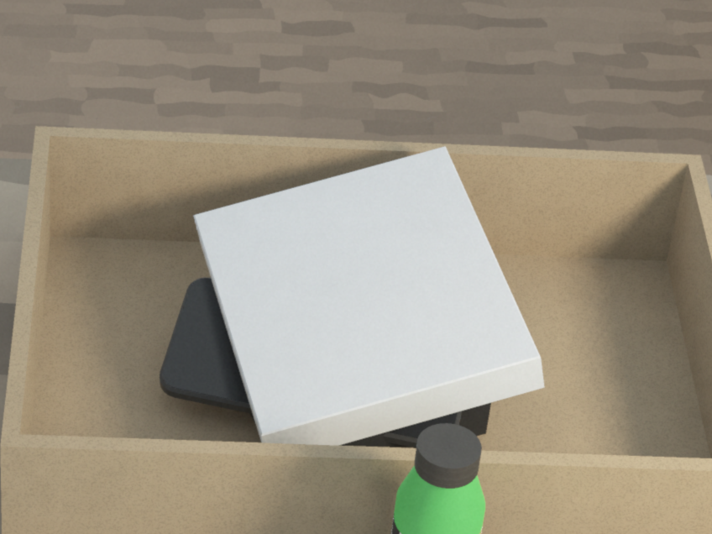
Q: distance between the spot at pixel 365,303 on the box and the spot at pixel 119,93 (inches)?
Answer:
64 in
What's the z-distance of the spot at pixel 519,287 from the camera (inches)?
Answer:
53.1 in
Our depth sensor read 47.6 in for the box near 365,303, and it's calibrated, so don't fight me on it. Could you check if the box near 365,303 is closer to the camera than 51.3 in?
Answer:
yep
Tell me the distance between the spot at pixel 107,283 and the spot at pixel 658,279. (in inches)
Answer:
12.7 in
